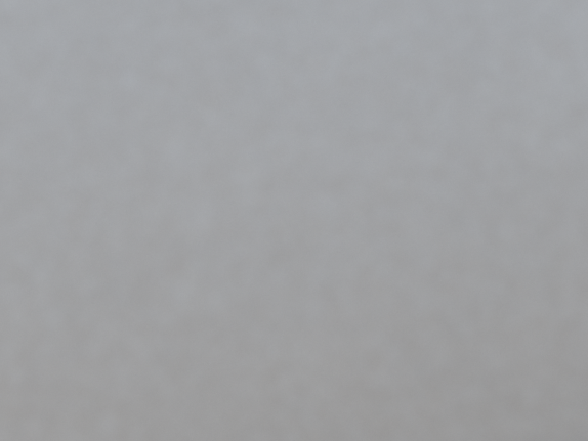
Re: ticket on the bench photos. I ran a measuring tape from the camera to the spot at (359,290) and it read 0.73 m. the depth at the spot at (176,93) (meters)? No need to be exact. It's 0.7 m away.
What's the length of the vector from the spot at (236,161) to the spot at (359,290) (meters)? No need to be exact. 0.03 m
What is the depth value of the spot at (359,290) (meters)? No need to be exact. Using the given value, 0.73 m.
